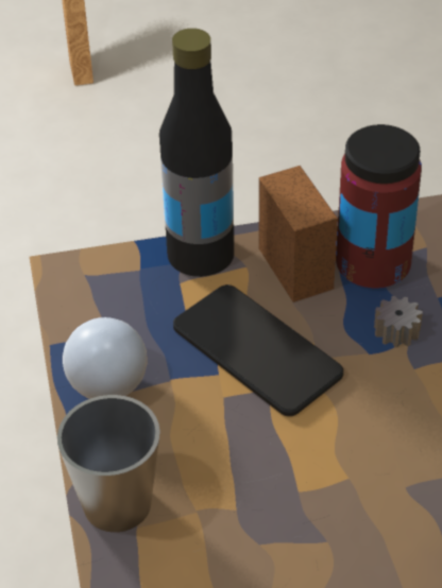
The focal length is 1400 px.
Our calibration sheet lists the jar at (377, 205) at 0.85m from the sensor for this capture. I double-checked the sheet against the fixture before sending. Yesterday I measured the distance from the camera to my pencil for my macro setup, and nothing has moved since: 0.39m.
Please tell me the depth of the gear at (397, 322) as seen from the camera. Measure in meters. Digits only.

0.865

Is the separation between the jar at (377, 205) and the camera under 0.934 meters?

yes

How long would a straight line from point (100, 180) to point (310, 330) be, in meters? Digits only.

1.156

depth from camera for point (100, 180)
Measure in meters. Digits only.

2.002

